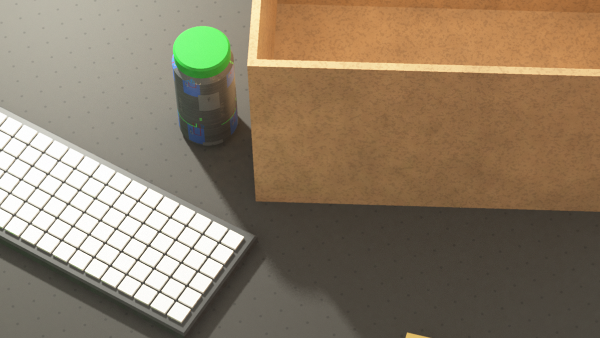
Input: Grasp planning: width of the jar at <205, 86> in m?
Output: 0.06 meters
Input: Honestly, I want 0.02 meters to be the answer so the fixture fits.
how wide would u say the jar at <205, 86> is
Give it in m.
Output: 0.06 meters
